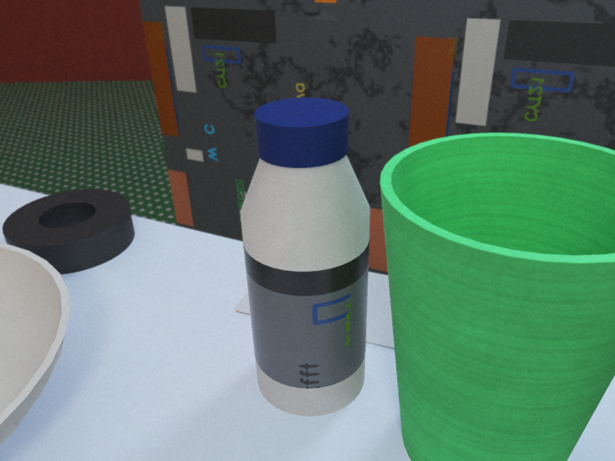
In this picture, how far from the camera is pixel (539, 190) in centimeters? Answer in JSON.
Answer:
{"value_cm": 18.5}
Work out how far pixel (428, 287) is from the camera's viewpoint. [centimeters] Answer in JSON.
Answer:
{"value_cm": 14}
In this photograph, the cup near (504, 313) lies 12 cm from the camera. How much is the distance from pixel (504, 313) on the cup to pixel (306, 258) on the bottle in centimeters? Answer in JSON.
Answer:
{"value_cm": 6.2}
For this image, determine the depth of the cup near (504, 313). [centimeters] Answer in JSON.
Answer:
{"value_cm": 12}
